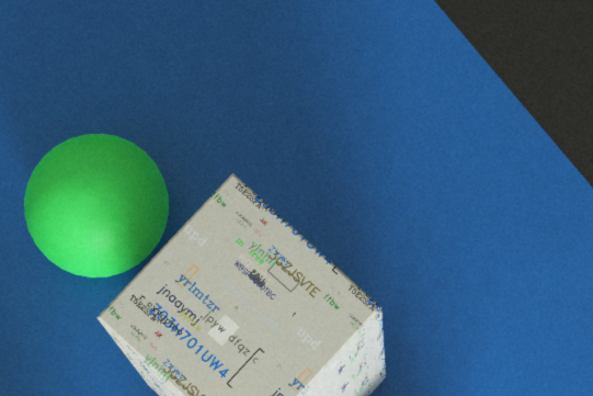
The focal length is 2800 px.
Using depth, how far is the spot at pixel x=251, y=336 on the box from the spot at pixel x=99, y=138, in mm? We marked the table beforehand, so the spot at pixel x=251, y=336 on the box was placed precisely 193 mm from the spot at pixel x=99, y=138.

193 mm

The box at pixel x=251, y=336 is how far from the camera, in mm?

around 948 mm

